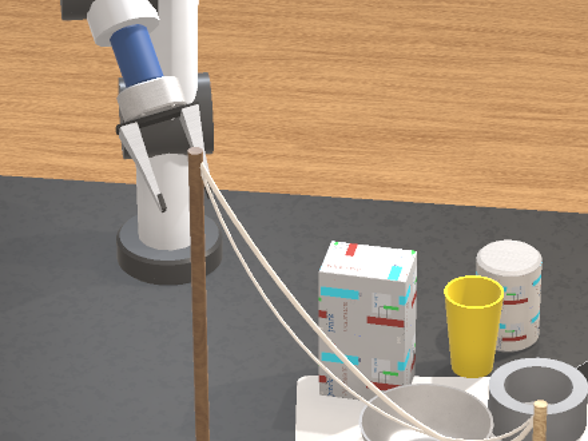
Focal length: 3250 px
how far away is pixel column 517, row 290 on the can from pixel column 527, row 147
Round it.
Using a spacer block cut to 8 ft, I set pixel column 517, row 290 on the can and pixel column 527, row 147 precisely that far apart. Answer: The straight-line distance between pixel column 517, row 290 on the can and pixel column 527, row 147 is 8 ft.
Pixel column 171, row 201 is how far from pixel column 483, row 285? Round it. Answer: The distance from pixel column 483, row 285 to pixel column 171, row 201 is 2 ft.
